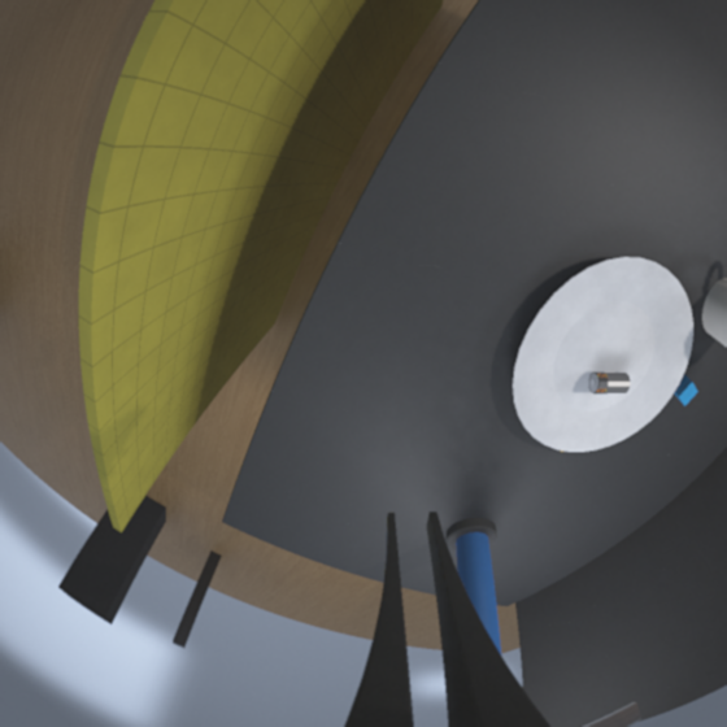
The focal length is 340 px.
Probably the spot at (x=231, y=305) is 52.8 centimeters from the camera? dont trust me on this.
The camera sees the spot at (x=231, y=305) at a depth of 66.4 centimeters.
